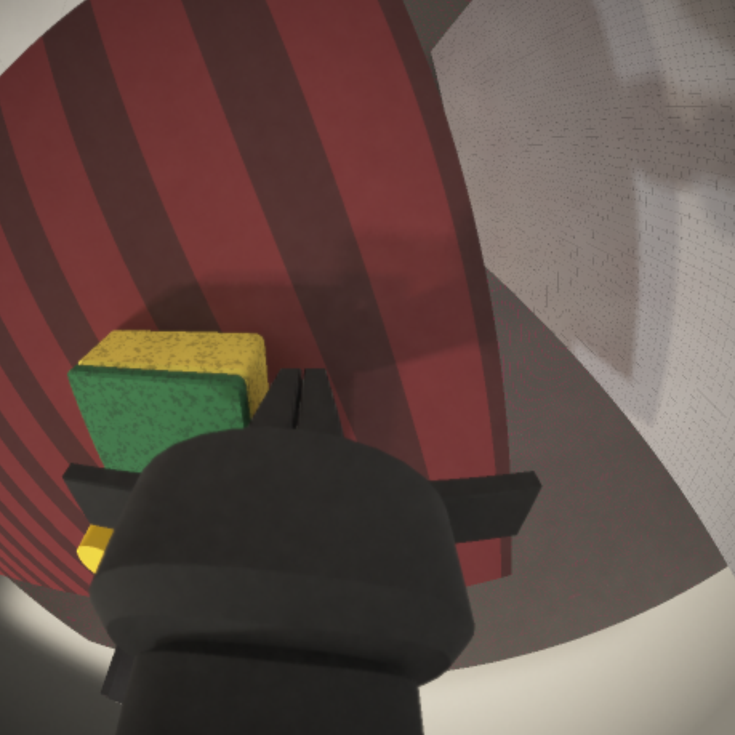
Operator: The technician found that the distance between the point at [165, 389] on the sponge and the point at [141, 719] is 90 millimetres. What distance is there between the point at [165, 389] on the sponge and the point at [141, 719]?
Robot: 90 millimetres
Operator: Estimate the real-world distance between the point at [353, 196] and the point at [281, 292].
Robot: 39 millimetres
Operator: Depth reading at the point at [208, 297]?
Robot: 122 millimetres
